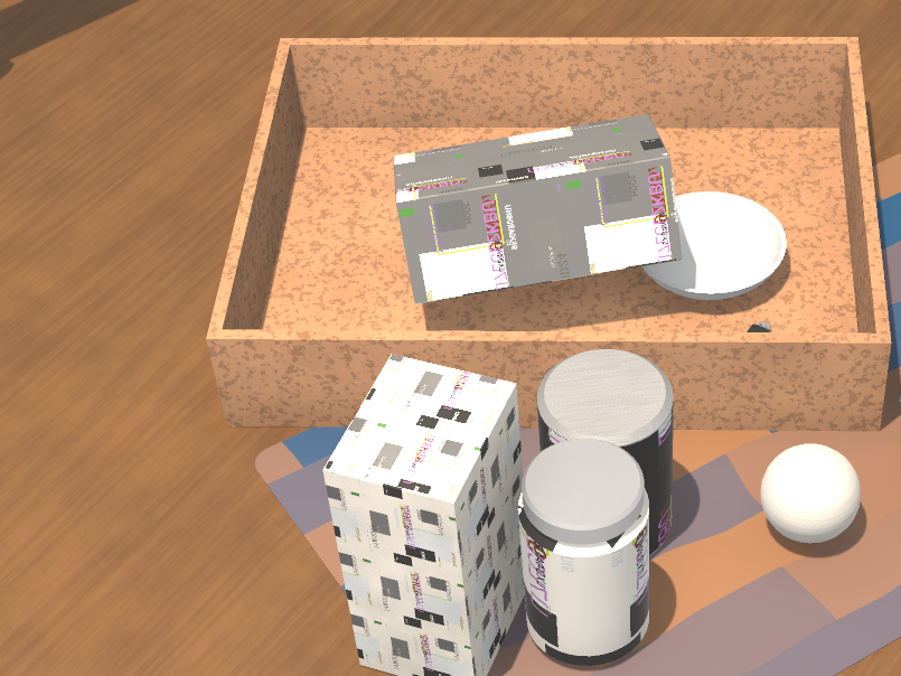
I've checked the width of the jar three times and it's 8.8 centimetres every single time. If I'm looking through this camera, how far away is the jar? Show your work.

Physical span ≈ 8.8 cm (given)
Endpoints: (522, 552), (648, 552)
Span in the image = 648 - 522 = 126 px
Focal length ≈ 1880 px
Depth = focal length * physical span / span in the image = 1880 * 8.8 / 126 = 131.3 cm
